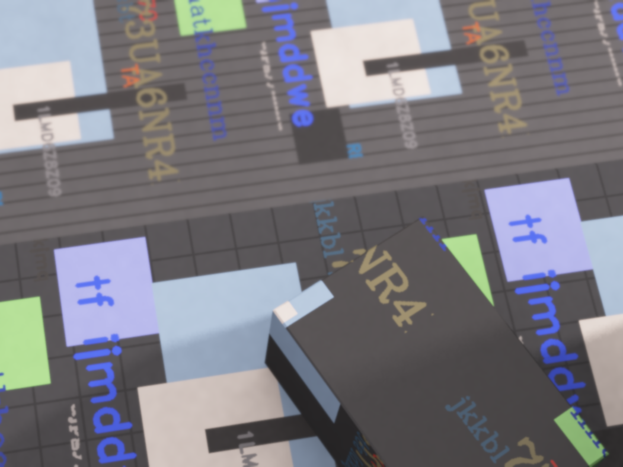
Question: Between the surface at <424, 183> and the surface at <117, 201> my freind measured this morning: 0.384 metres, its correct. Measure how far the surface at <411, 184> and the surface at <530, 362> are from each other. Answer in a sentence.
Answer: It comes to 1.127 metres.

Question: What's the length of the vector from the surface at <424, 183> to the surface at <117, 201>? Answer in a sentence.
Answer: The stated value is 0.384 metres.

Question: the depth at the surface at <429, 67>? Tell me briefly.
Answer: 2.027 metres.

